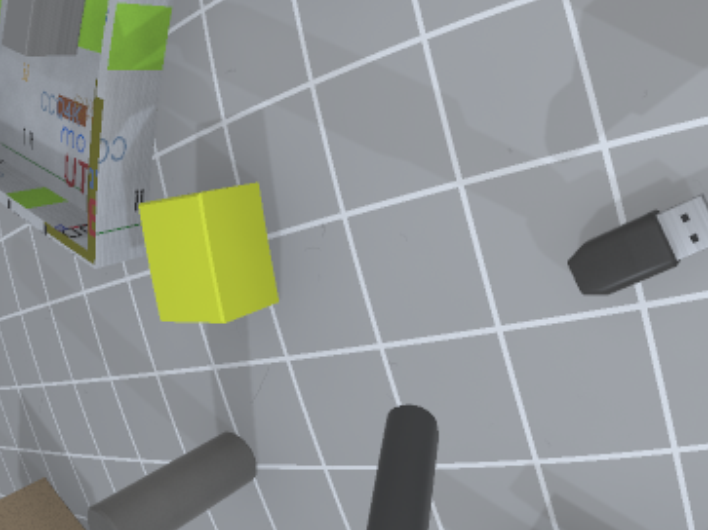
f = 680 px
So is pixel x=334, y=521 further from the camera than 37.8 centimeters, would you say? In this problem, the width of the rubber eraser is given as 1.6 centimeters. No
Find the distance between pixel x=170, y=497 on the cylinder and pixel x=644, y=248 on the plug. 17.9 centimeters
